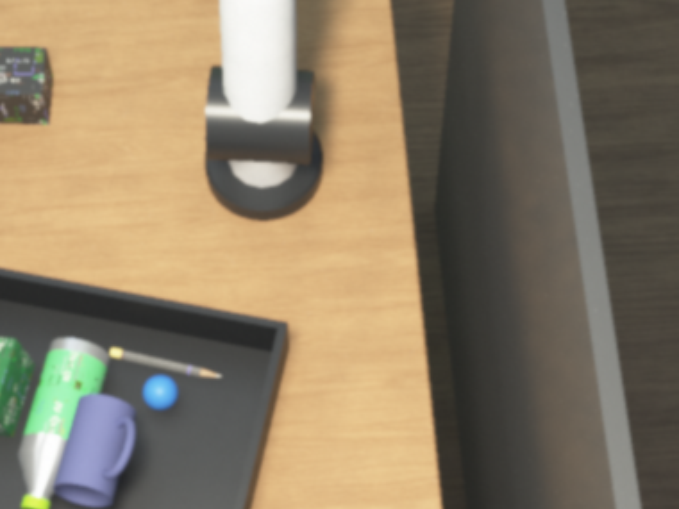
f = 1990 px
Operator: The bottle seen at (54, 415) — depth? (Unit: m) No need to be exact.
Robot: Around 2.2 m
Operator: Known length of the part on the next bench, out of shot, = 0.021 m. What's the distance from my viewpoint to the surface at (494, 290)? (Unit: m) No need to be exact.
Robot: Around 2.4 m
